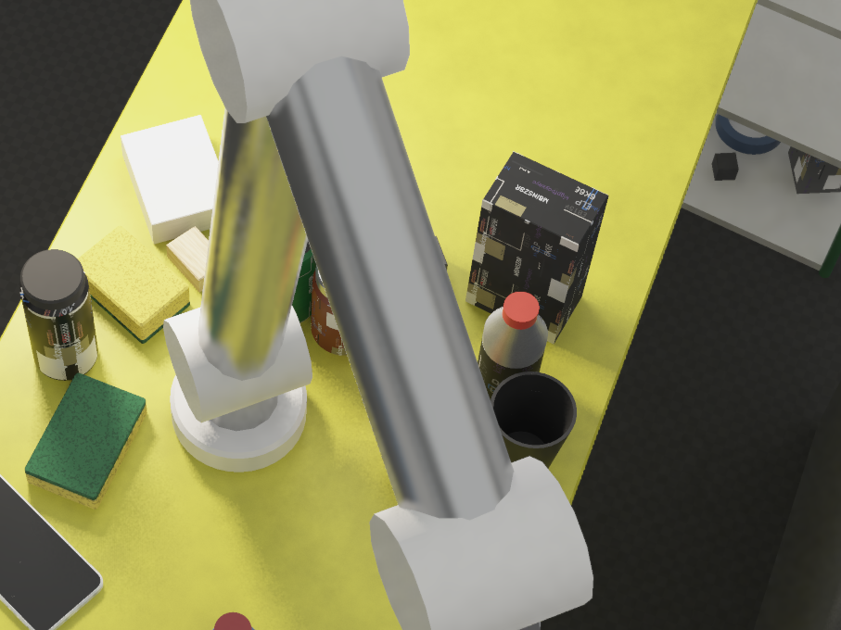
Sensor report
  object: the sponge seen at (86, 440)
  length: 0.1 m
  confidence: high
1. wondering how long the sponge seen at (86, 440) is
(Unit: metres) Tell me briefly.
The true length of the sponge seen at (86, 440), not its pixel size, is 0.1 m.
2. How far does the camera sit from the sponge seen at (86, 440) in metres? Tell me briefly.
The distance between the lens and the sponge seen at (86, 440) is 1.6 m.
